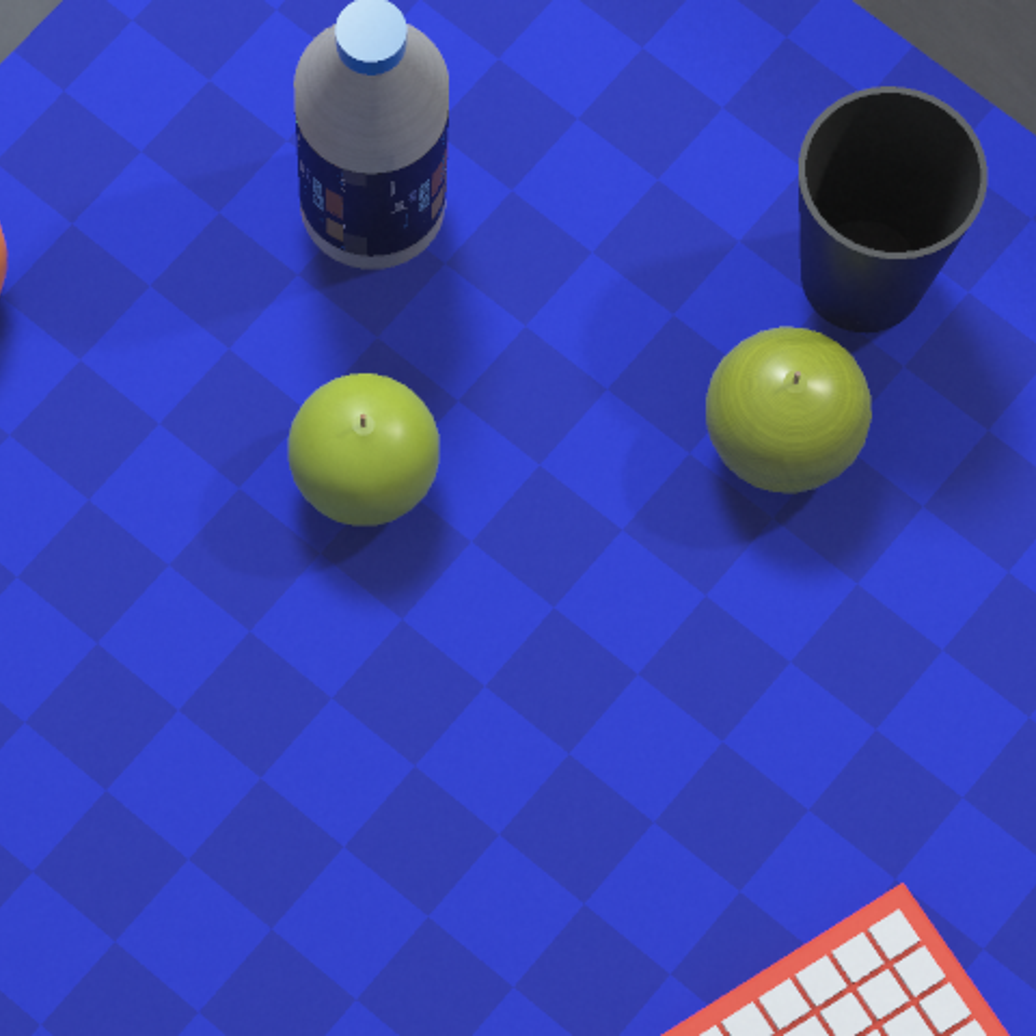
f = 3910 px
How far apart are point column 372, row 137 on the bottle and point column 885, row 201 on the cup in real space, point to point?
Straight line: 0.26 meters.

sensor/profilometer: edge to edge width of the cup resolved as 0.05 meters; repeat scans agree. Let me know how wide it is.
According to the information above, 0.05 meters.

